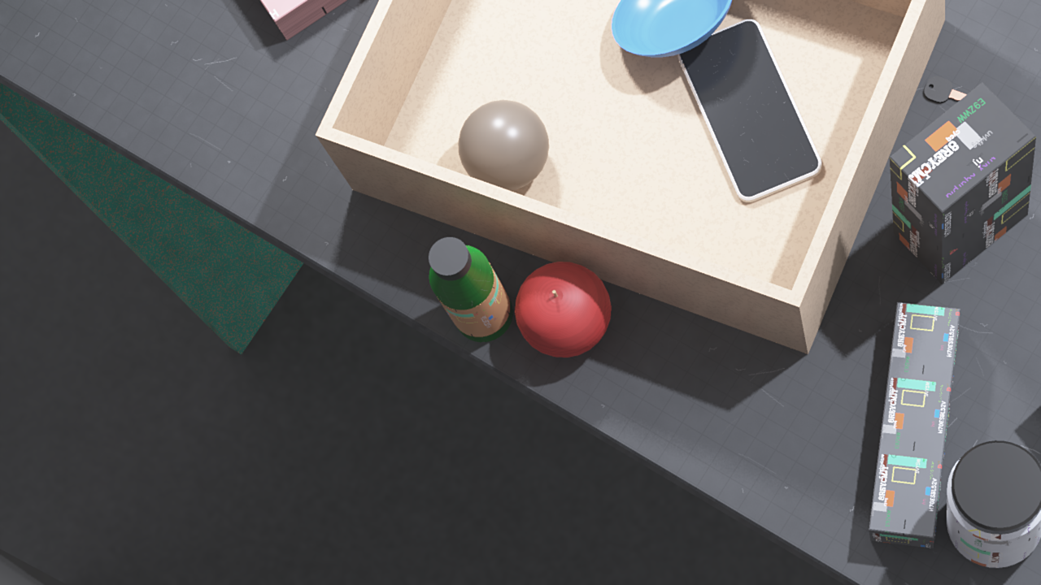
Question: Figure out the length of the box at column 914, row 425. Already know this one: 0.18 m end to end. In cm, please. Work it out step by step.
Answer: Real size ≈ 18.0 cm (your figure)
No estimate is needed, so the answer is 18.0 cm.
